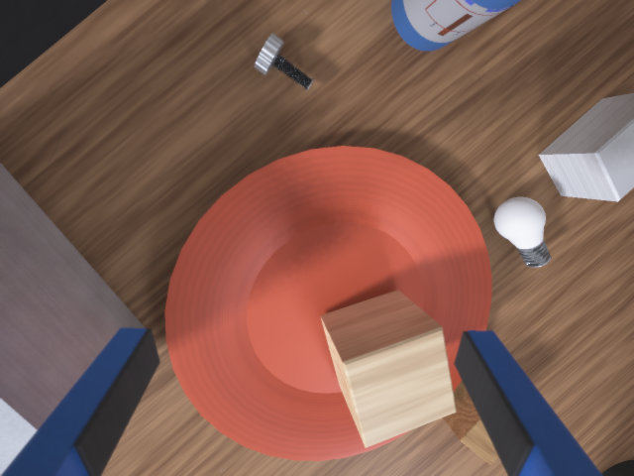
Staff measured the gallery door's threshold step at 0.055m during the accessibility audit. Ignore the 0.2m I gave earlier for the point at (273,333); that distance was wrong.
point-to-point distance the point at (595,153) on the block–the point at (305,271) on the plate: 0.183m
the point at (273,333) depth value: 0.215m
